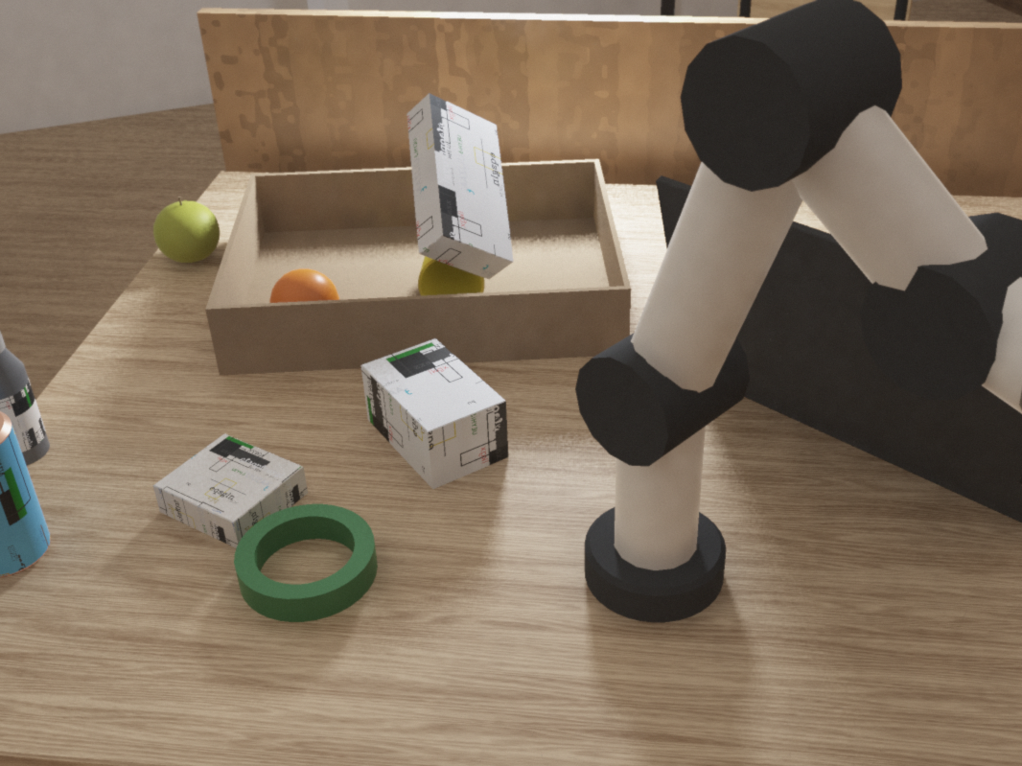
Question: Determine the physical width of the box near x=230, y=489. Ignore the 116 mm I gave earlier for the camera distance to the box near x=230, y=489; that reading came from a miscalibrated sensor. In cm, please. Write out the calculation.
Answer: Depth ≈ 96.4 cm
Edges: (185, 523), (276, 455)
Size in the image = sqrt((276 - 185)^2 + (523 - 455)^2) = 114 px
Focal length ≈ 1170 px
Real size = depth * size in the image / focal length = 96.4 * 114 / 1170 = 9.4 cm
